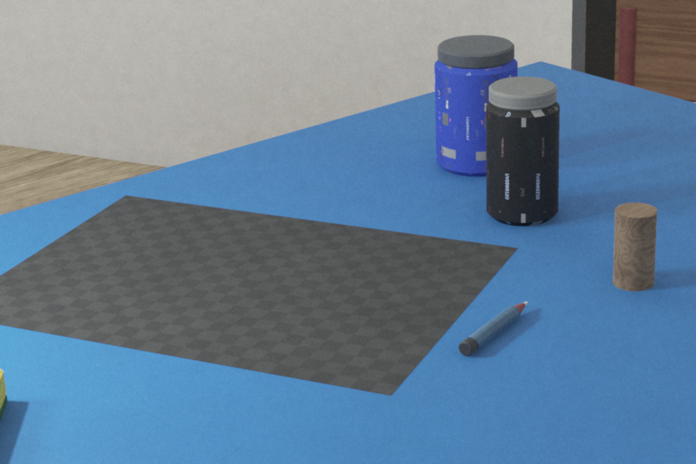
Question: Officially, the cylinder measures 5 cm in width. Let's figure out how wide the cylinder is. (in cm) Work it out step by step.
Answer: Real size ≈ 5.0 cm (your figure)
There's nothing to calculate: the width is 5.0 cm.
